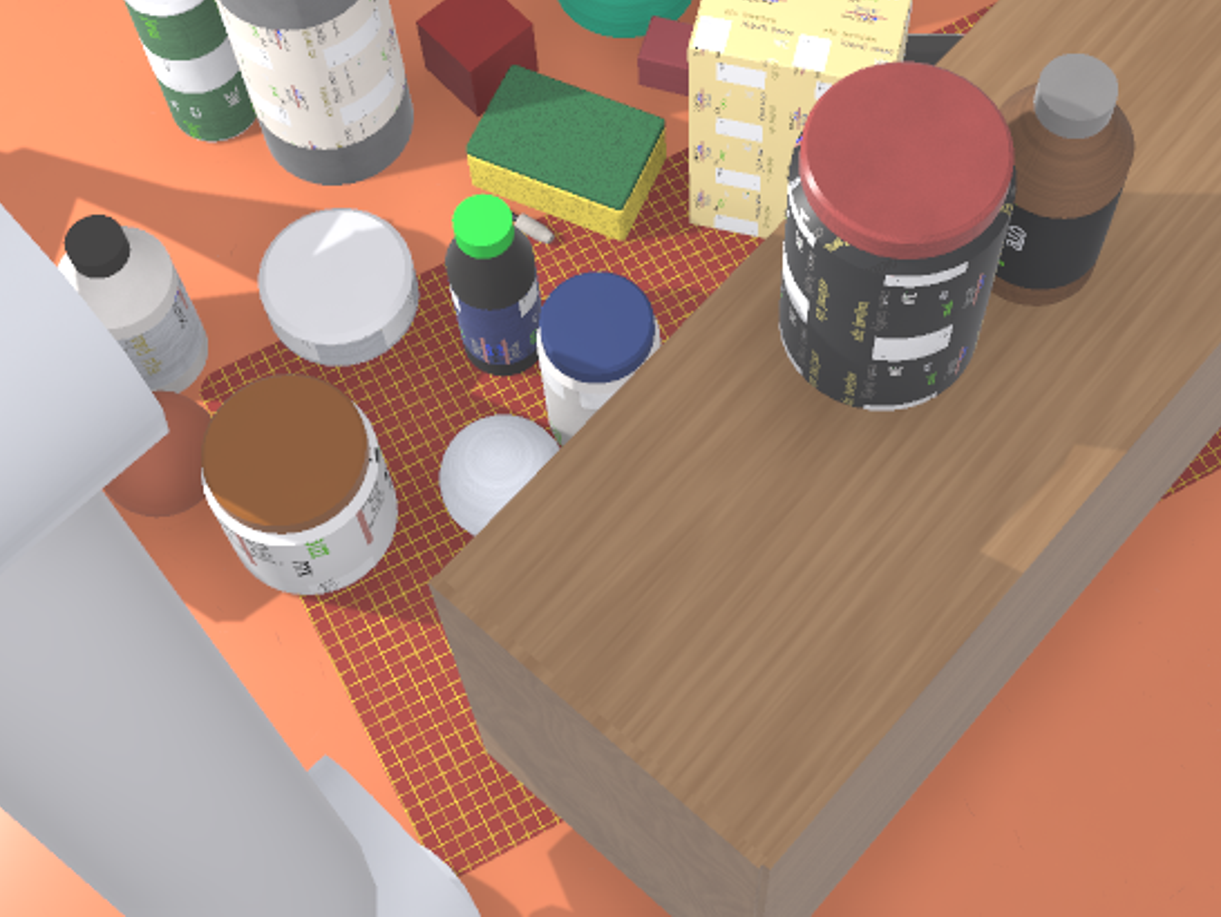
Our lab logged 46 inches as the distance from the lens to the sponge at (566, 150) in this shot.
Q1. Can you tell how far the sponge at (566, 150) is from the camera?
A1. The depth is 46 inches.

